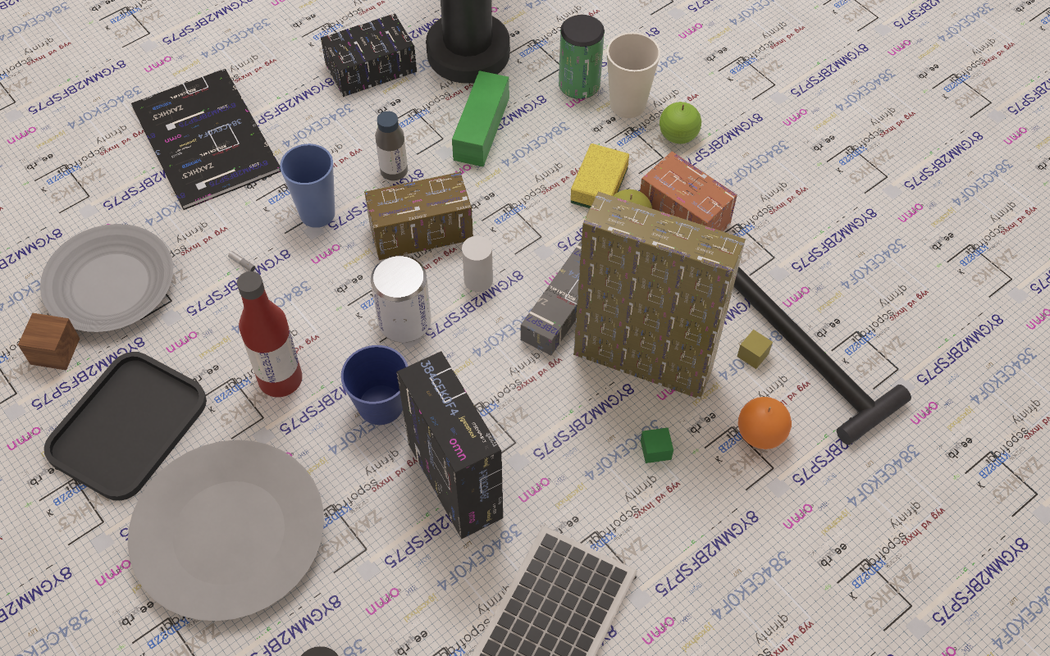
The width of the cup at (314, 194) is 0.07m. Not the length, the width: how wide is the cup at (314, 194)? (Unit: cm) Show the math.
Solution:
True size = 7.0 cm, as given
No estimate is needed, so the answer is 7.0 cm.
